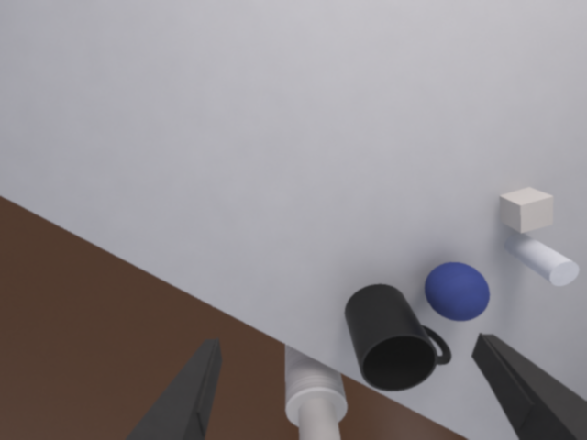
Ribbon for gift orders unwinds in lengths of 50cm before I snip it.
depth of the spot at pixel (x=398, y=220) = 35.4cm
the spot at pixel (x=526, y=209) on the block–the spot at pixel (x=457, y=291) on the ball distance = 11.1cm
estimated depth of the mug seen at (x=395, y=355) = 37.6cm
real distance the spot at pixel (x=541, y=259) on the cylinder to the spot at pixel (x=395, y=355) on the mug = 19.2cm
